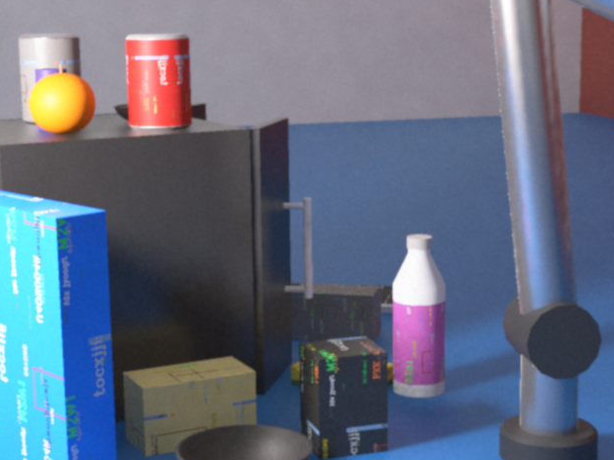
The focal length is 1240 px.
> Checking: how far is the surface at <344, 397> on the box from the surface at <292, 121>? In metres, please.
Around 3.626 m.
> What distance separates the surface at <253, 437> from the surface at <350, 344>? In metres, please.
Around 0.147 m.
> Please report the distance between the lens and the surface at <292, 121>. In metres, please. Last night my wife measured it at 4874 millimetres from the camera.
4.874 m.
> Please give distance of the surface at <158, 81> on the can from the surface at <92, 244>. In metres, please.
Around 0.338 m.
